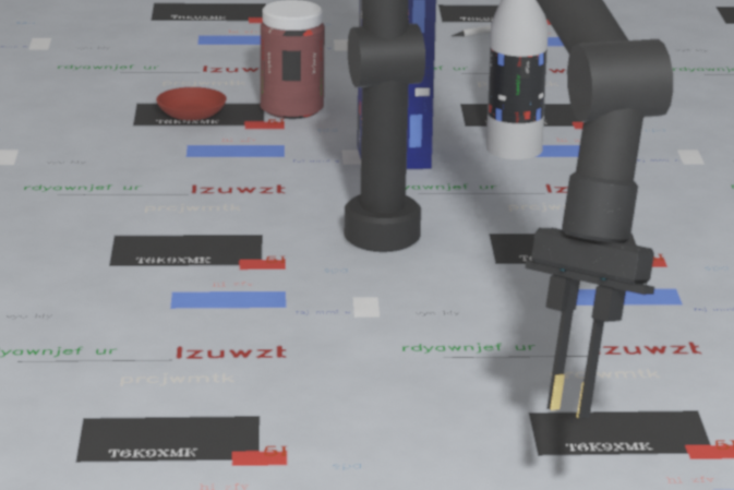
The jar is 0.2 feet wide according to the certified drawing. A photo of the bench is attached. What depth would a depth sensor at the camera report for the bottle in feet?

6.5 feet.

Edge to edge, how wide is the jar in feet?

It's 0.2 feet.

